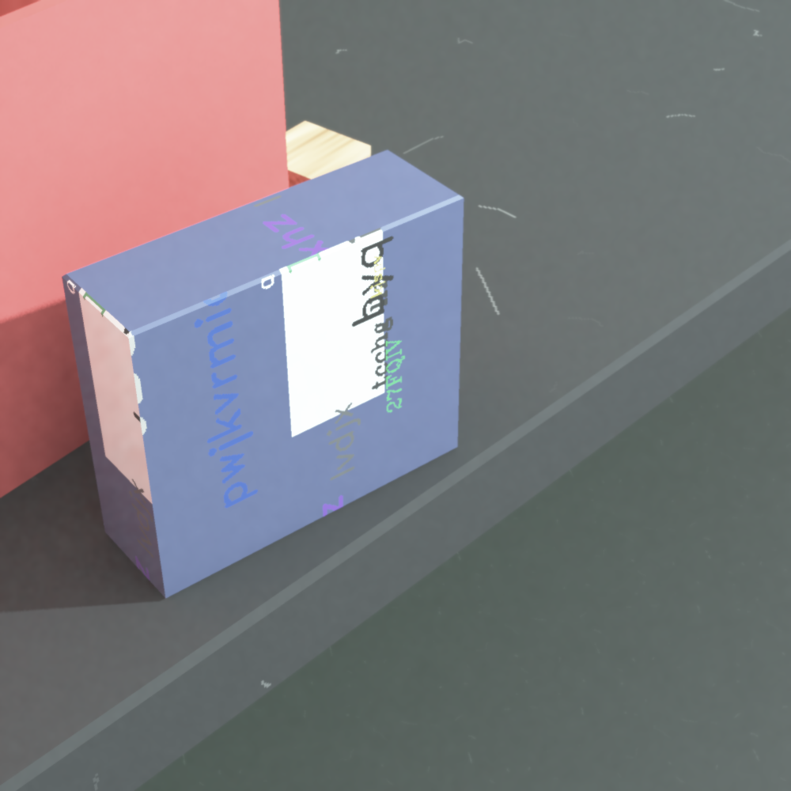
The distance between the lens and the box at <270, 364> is 34.2 centimeters.
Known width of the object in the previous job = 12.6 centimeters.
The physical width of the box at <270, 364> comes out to 9.6 centimeters.
